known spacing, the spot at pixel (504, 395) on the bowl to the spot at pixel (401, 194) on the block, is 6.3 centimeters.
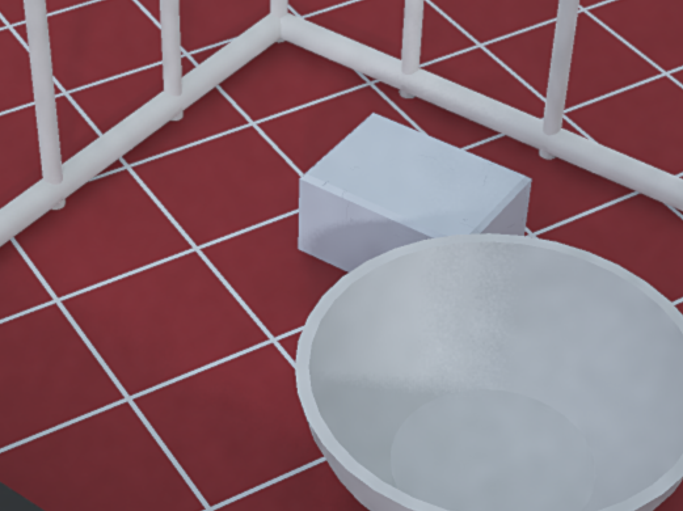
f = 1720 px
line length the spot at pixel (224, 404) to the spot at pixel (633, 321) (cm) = 10.7
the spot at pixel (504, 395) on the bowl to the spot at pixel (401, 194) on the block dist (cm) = 6.3
